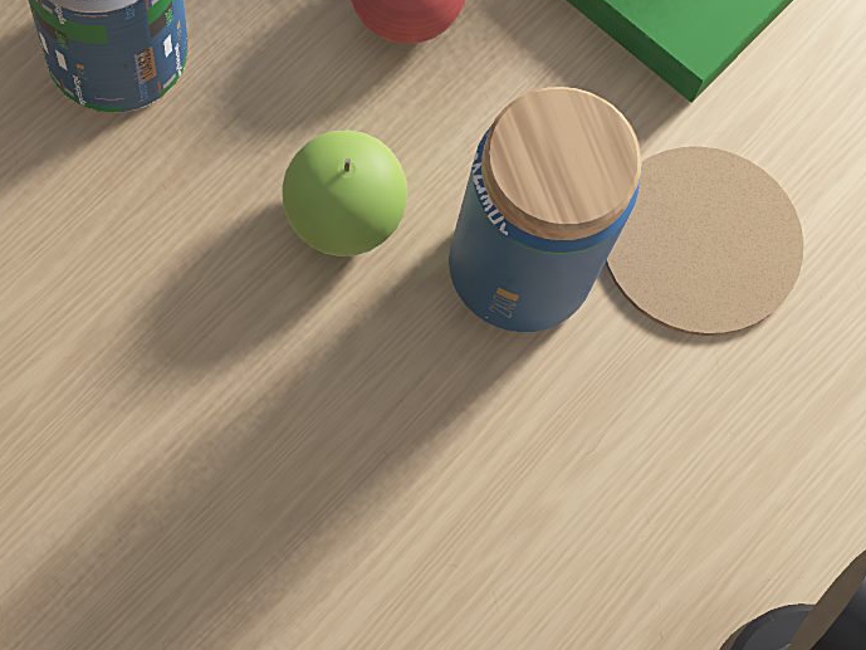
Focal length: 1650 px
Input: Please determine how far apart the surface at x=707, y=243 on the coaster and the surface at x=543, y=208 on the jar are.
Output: 16.7 cm
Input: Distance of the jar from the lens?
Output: 68.6 cm
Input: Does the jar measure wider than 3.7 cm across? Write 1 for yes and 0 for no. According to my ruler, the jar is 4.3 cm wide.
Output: 1
